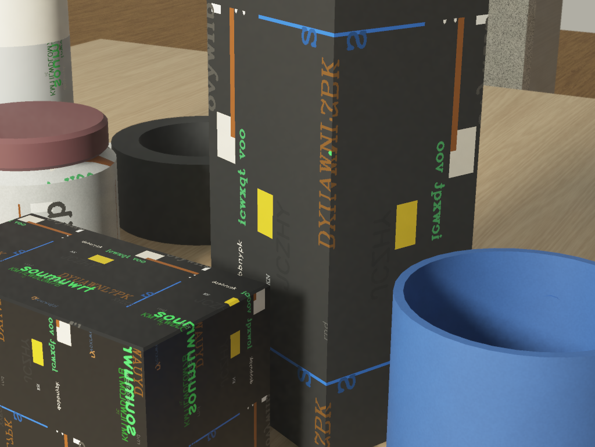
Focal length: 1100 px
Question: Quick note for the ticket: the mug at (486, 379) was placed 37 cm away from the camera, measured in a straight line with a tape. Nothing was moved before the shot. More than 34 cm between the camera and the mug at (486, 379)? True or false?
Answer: true

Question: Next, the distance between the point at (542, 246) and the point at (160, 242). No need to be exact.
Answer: 27 cm

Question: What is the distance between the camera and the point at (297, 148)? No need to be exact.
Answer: 48 cm

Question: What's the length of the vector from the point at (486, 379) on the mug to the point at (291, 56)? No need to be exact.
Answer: 17 cm

